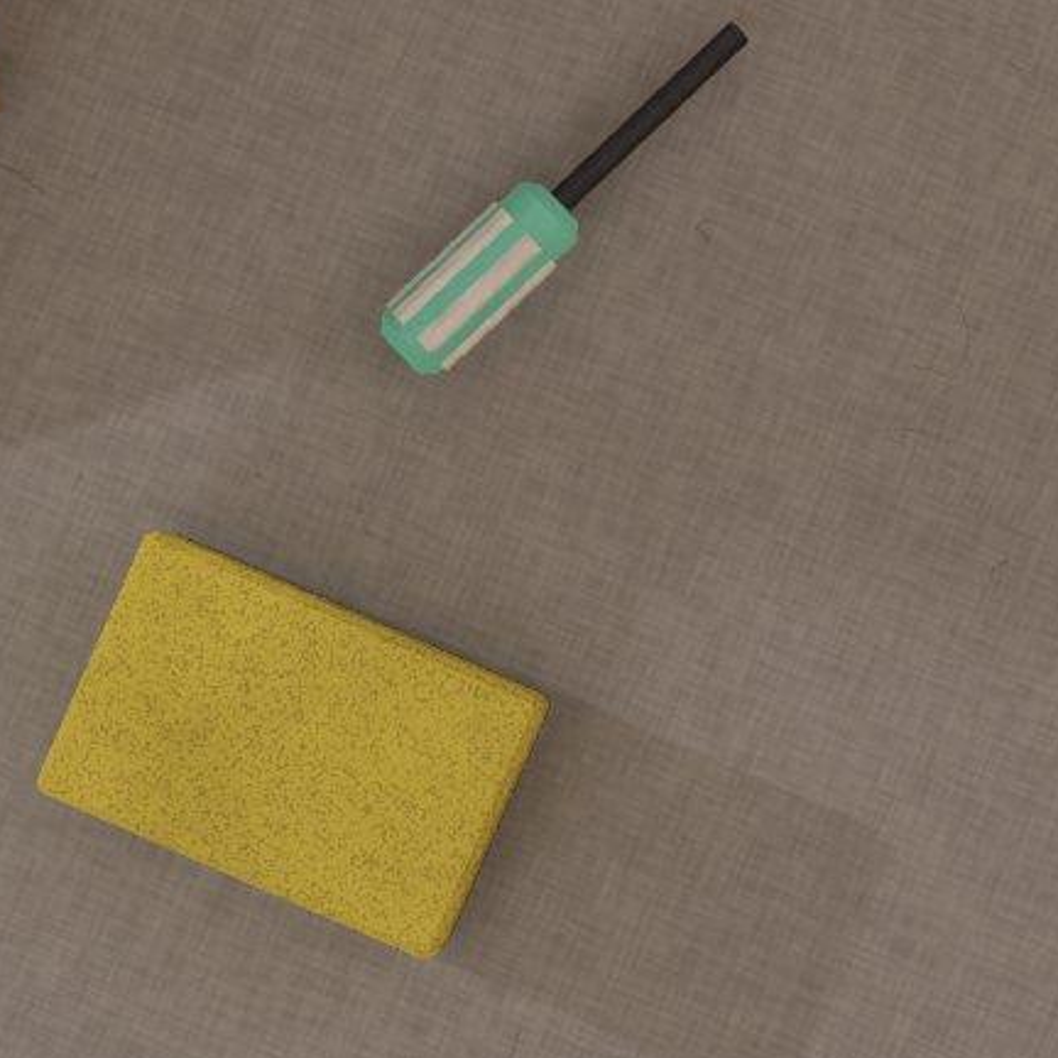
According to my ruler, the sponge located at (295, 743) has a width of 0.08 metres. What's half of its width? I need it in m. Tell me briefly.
That comes to 0.04 metres.
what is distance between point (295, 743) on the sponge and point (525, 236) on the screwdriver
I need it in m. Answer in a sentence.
As the crow flies, point (295, 743) on the sponge to point (525, 236) on the screwdriver is 0.16 metres.
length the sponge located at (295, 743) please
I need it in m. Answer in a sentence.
The overall length of the sponge located at (295, 743) works out to 0.12 metres.
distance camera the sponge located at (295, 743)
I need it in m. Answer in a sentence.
The depth at the sponge located at (295, 743) is 1.23 metres.
